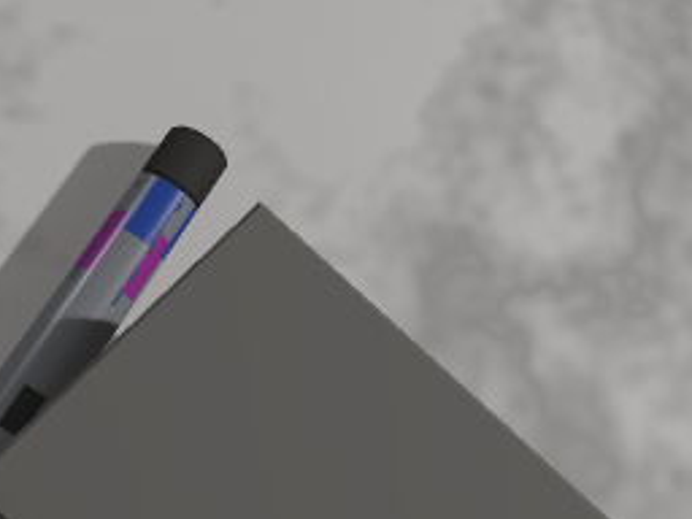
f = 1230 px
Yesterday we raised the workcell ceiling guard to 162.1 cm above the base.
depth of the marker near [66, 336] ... 21.6 cm
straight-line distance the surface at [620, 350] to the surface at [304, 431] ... 10.2 cm
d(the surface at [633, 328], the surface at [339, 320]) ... 9.9 cm
